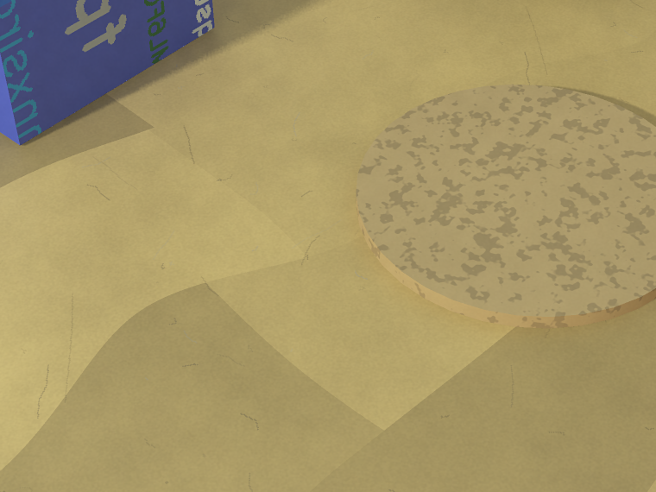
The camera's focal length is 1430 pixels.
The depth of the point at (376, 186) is 37.1 centimeters.
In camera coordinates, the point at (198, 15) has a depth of 42 centimeters.
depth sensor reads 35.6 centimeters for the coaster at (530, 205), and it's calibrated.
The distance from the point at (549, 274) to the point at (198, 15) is 13.6 centimeters.
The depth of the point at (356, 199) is 36.1 centimeters.
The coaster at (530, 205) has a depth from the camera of 35.6 centimeters.
